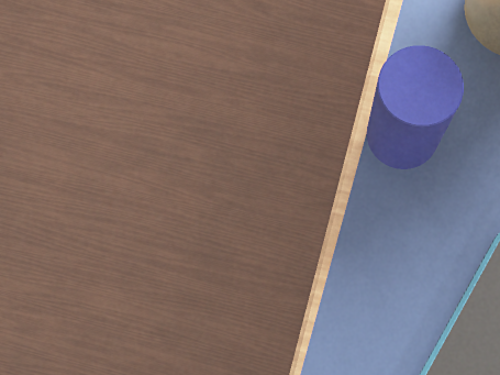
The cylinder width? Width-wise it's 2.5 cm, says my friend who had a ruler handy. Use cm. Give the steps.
Actual size = 2.5 cm (as stated)
No estimate is needed, so the answer is 2.5 cm.
